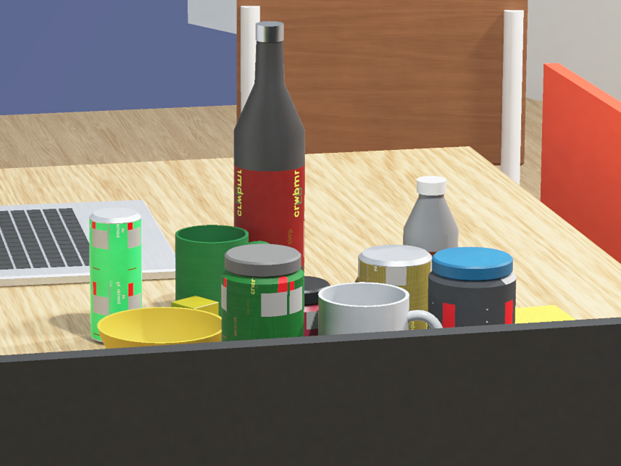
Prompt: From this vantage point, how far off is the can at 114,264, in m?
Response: 3.1

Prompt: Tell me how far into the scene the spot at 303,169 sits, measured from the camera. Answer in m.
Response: 3.26

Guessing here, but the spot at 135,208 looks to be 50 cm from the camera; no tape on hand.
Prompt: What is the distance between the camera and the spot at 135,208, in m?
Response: 3.64

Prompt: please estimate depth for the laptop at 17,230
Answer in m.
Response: 3.54

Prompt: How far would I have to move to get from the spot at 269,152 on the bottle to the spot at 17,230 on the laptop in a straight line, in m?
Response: 0.44

